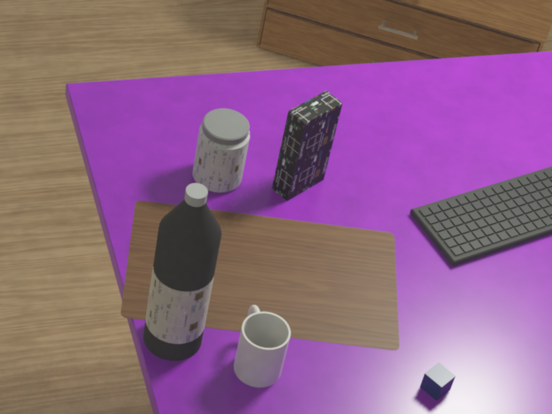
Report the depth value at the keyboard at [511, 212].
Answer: Approx. 2.5 meters.
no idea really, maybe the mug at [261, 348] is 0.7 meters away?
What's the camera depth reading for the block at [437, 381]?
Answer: Approx. 2.2 meters.
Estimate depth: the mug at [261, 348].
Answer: Approx. 2.1 meters.
